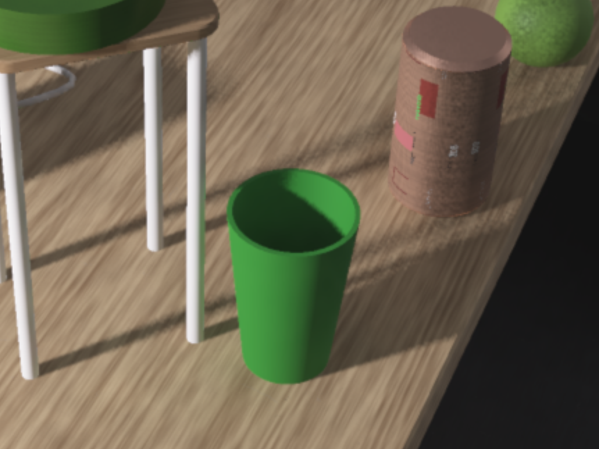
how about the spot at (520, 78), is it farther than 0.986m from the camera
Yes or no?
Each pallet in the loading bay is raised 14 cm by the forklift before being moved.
Yes
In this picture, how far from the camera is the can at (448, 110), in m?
Approximately 1.084m
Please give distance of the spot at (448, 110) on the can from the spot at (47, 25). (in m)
Approximately 0.307m
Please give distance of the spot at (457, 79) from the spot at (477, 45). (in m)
Approximately 0.027m
